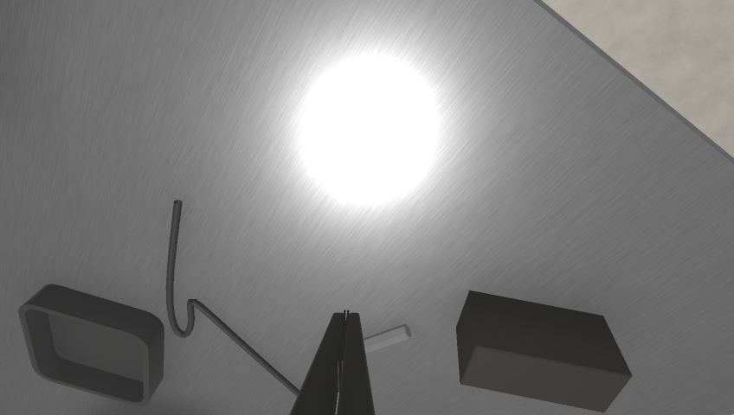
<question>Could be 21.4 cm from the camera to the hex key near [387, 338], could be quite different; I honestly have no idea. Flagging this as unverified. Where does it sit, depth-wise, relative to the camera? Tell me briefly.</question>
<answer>Approximately 26.9 cm.</answer>
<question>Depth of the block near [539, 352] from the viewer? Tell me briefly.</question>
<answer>It's about 21.5 cm away.</answer>
